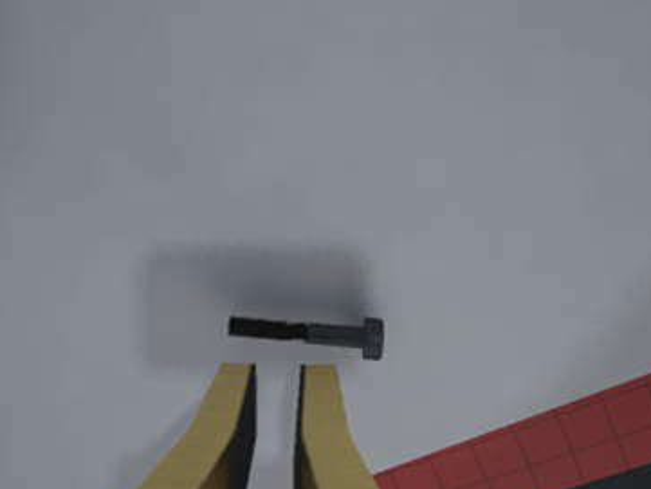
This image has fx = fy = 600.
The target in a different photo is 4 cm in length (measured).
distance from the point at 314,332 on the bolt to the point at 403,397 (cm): 4
